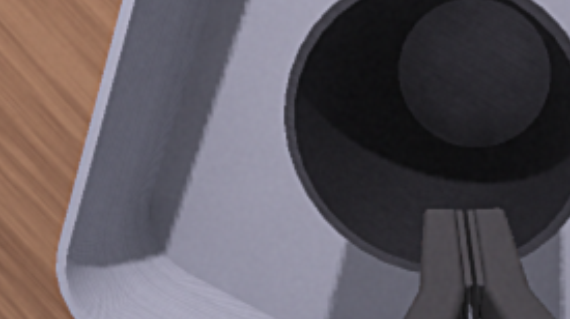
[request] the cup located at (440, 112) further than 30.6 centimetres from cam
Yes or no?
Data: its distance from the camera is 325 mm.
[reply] yes
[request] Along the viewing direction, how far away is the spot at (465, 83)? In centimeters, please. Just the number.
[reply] 31.7
